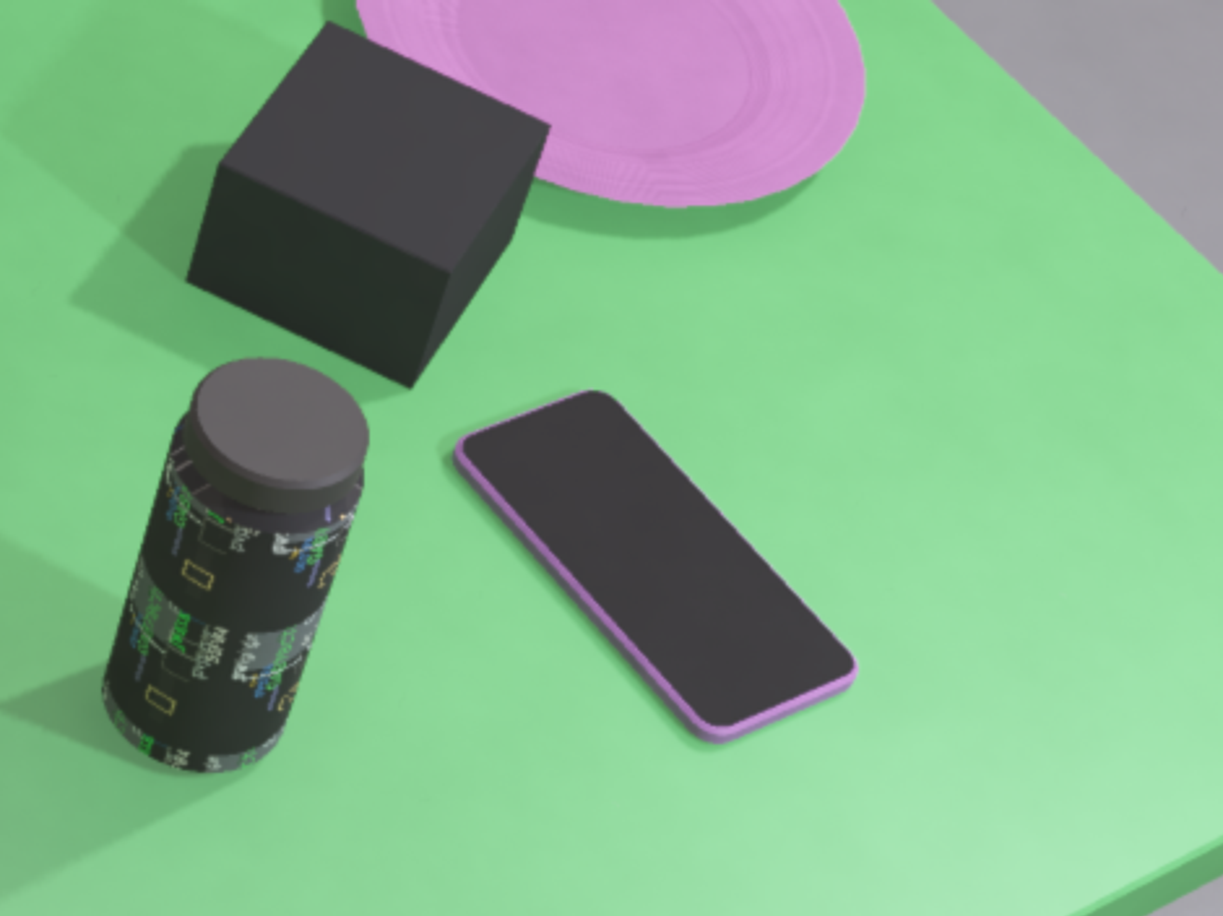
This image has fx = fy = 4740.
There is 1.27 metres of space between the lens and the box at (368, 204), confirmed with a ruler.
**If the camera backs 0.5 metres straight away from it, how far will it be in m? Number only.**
1.77

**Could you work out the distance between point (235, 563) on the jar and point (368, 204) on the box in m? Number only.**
0.18

